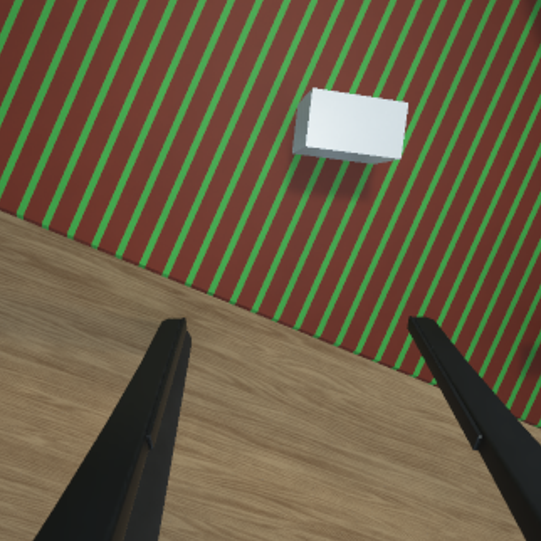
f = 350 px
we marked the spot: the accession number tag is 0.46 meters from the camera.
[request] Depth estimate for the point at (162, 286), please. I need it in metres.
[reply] 0.913 m
